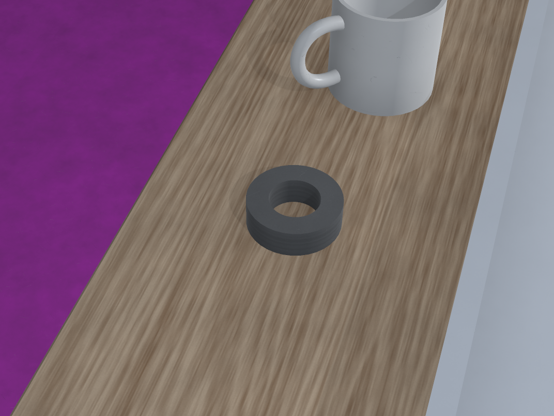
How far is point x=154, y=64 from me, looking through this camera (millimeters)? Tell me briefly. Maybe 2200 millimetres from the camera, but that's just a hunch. Somewhere near 2053 millimetres.
